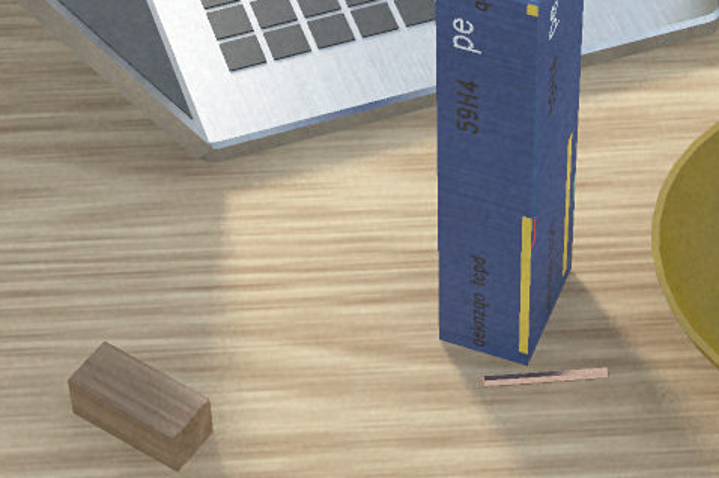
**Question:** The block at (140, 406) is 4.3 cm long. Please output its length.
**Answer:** 4.3 cm

